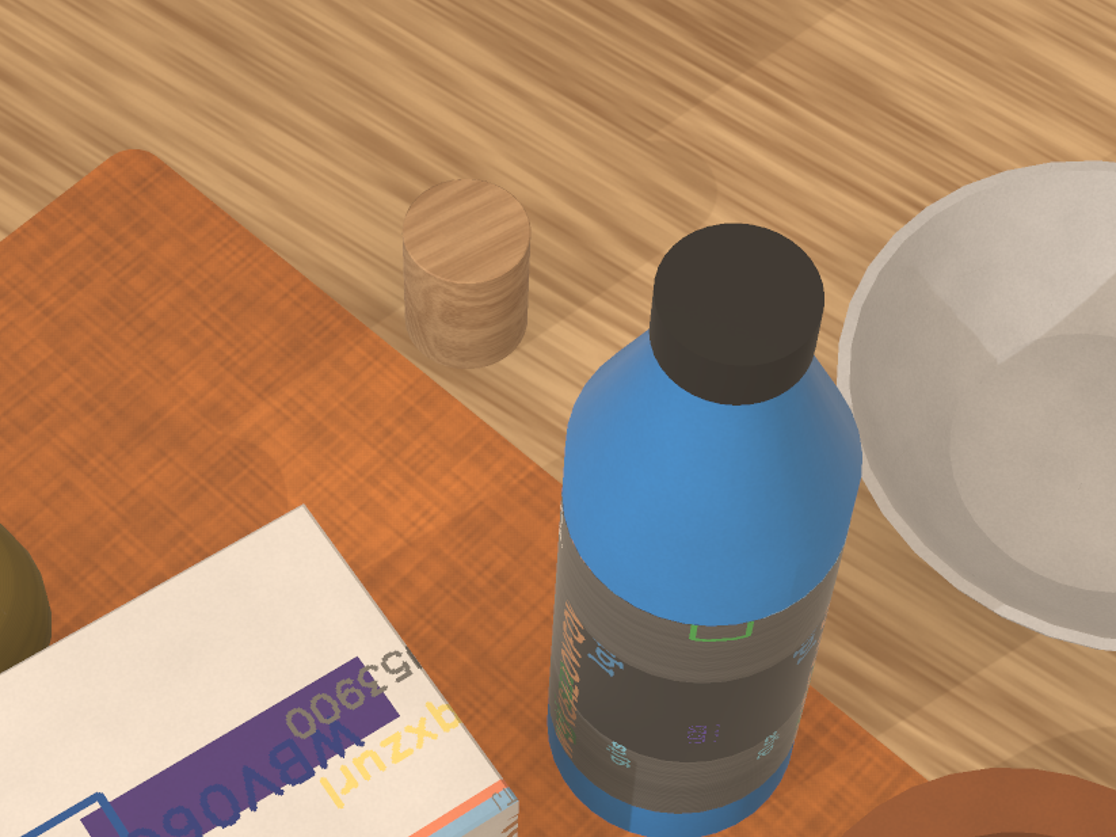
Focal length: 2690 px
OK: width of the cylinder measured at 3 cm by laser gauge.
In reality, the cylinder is 3 cm wide.
